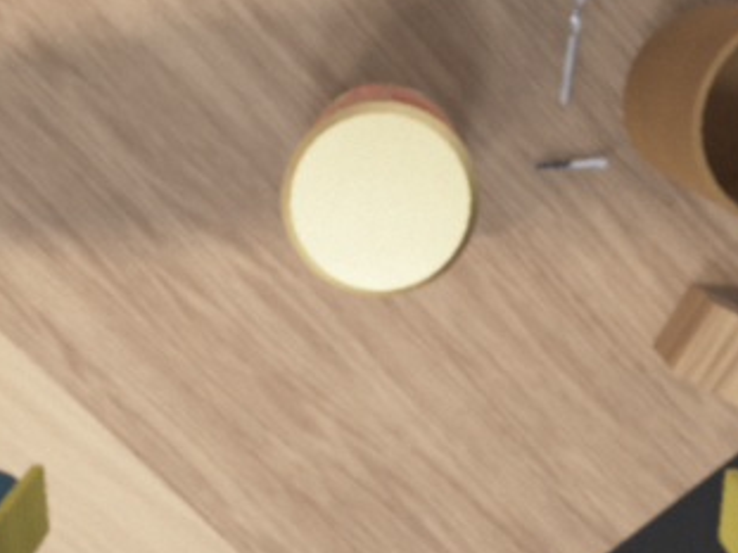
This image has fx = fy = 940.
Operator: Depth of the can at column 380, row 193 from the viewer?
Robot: 13.7 inches
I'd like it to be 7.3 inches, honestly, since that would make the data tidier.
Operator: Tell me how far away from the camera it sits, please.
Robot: 13.7 inches
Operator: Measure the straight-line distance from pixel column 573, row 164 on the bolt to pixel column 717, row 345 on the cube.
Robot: 4.2 inches
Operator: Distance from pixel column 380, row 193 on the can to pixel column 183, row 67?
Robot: 5.9 inches
